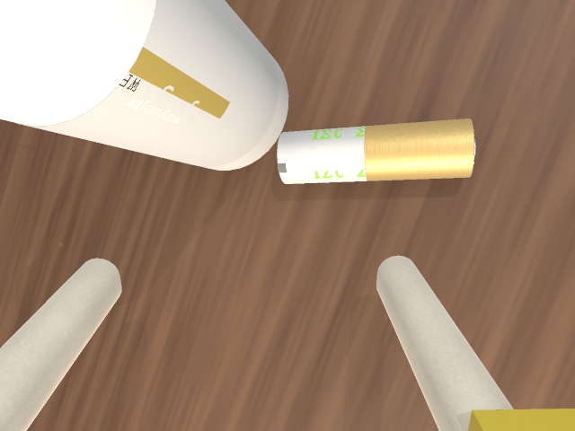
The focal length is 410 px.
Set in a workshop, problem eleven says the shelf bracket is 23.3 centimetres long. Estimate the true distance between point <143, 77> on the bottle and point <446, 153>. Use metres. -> 0.1 m
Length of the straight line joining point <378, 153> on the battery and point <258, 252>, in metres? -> 0.069 m
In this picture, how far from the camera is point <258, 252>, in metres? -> 0.182 m
